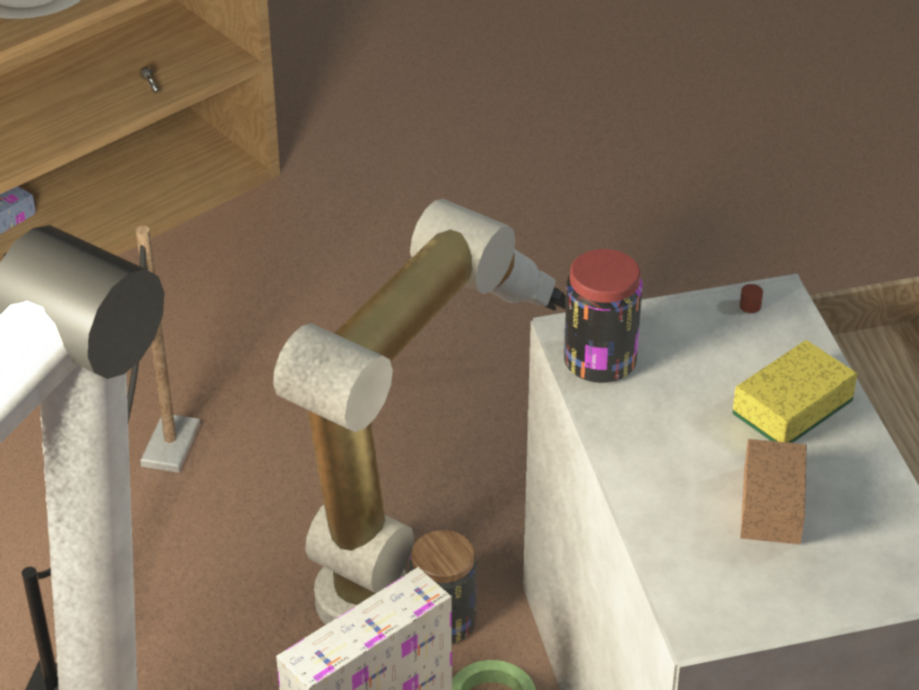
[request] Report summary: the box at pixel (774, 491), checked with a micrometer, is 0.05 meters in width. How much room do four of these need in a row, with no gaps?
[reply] It works out to 0.2 meters.
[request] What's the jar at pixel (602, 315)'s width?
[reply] The jar at pixel (602, 315) has a width of 0.06 meters.
